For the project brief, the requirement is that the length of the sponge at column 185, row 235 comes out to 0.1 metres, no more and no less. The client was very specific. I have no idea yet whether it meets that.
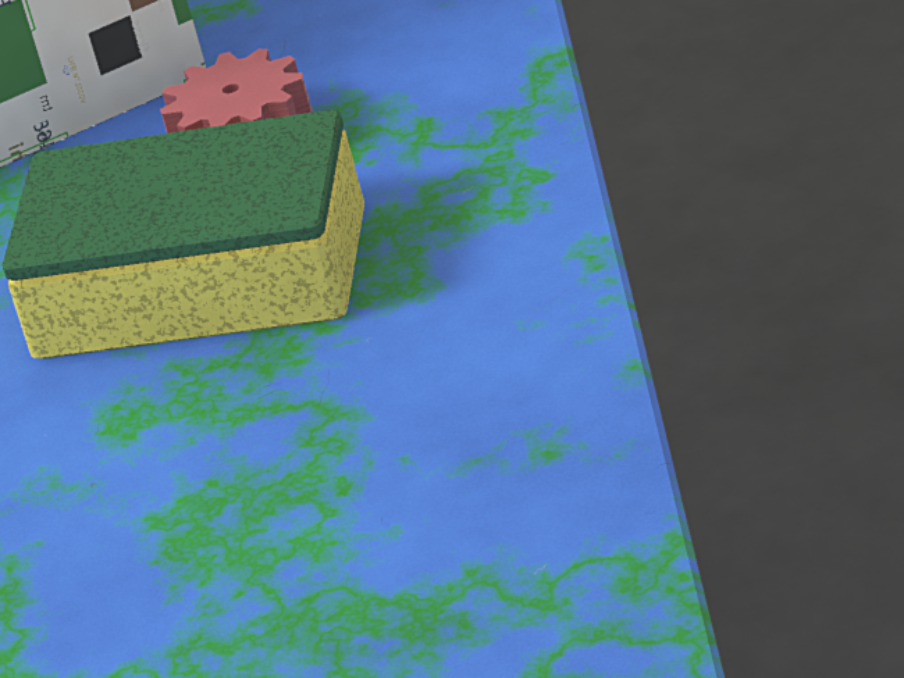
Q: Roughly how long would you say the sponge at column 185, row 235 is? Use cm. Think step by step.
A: Depth ≈ 139.4 cm
Opposite edges: (3, 261), (361, 210)
Span in the image = √((361 − 3)² + (261 − 210)²) = 362 px
Focal length ≈ 4520 px
Actual span = depth × span in the image / focal length = 139.4 × 362 / 4520 = 11.2 cm
